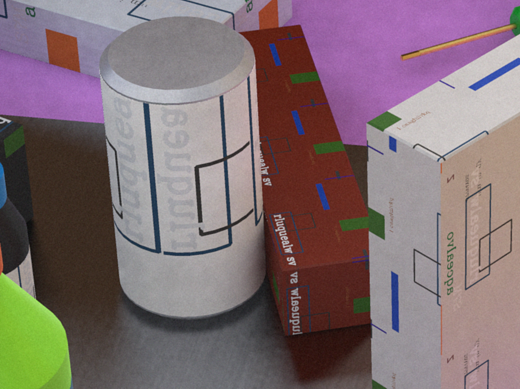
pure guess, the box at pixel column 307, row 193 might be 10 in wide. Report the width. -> 1.6 in.
